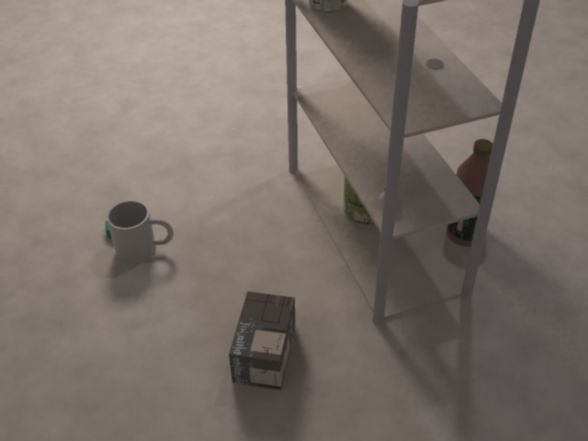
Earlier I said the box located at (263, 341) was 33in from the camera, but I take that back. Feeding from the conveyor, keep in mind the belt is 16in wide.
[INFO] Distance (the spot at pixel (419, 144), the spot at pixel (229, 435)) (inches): 21
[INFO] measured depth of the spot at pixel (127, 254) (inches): 51
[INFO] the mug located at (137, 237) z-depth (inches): 50
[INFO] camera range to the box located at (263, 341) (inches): 43
